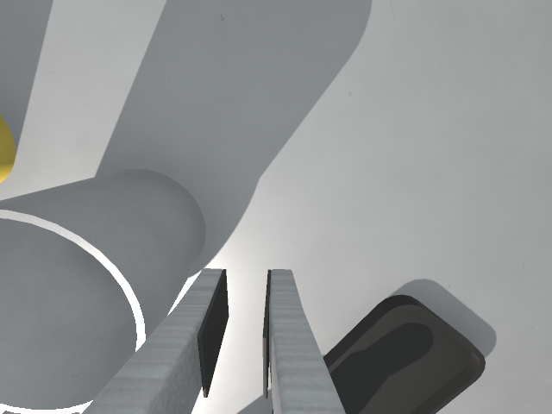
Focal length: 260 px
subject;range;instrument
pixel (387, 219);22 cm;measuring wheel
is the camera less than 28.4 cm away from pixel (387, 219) Yes
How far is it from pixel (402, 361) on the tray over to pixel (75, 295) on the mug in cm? 29.2 cm
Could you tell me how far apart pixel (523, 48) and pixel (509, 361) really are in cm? 29 cm
